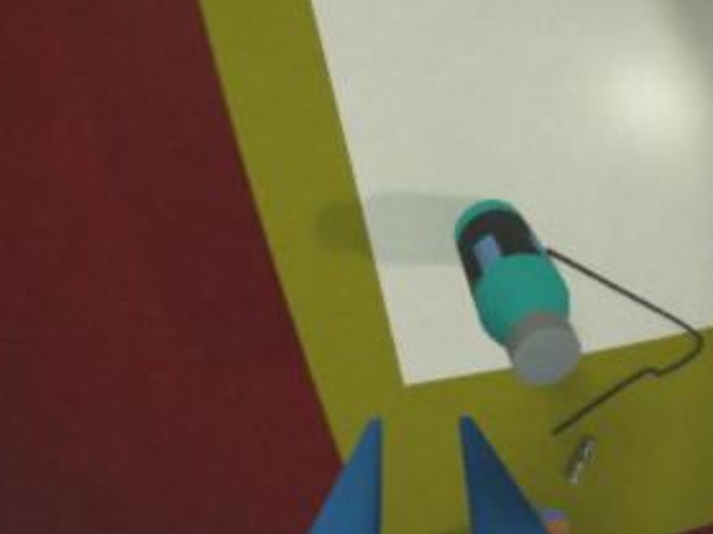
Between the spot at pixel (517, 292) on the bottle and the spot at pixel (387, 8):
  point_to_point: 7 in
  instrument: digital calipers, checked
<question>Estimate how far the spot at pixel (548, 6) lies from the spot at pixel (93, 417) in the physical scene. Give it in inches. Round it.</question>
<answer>~74 in</answer>
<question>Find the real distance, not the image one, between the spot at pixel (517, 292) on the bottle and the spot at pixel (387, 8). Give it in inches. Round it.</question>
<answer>7 in</answer>
